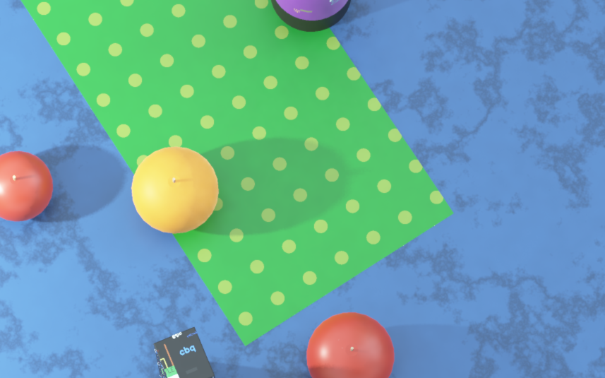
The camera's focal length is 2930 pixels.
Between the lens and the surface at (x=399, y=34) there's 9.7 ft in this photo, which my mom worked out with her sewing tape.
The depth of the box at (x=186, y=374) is 8.8 ft.
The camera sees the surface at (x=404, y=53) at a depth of 9.7 ft.
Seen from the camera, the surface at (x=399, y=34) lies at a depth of 9.7 ft.
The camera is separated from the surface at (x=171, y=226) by 9.4 ft.
